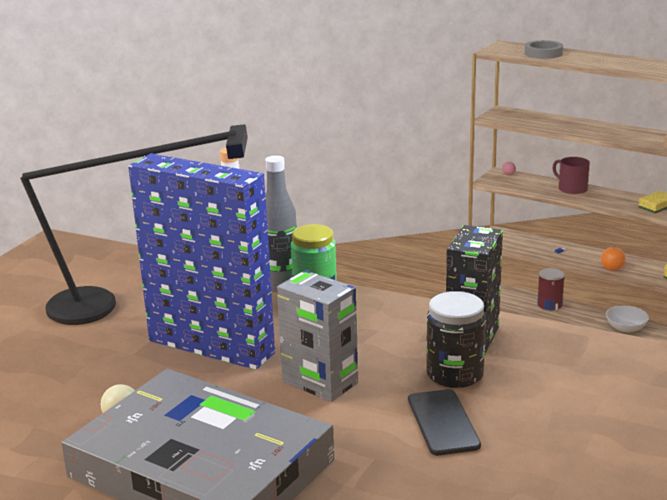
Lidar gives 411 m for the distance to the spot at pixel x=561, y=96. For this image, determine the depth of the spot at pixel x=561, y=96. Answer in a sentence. I think there's been a mix-up: it looks like 411 cm, not 411 m.
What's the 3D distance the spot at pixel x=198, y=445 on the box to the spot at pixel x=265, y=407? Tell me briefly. Straight line: 11 cm.
